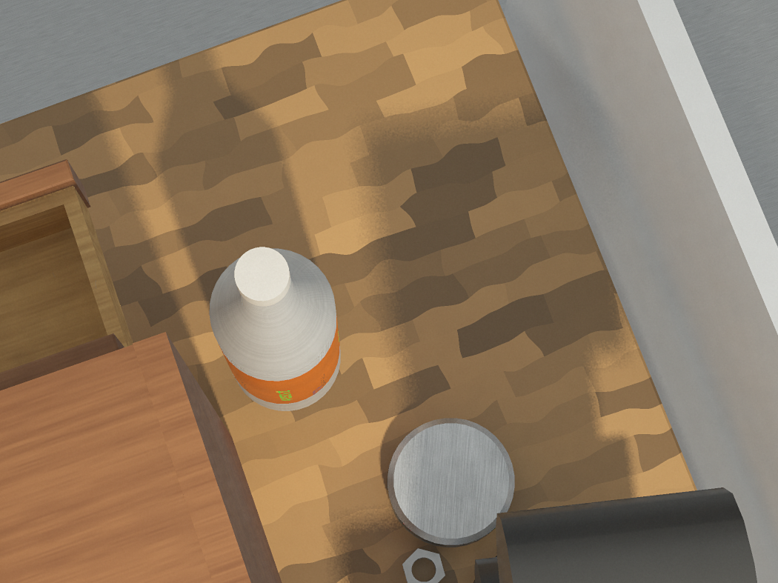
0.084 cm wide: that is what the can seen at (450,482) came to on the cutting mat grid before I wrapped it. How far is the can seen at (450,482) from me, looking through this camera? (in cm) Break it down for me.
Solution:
0.084 cm can't be right, so I'll go by the picture.
Real span ≈ 8.4 cm
Opposite edges: (387, 482), (514, 482)
Span in the image = 514 − 387 = 127 px
Focal length ≈ 2030 px
Distance from the camera = focal length × real span ÷ span in the image = 2030 × 8.4 ÷ 127 = 134.3 cm
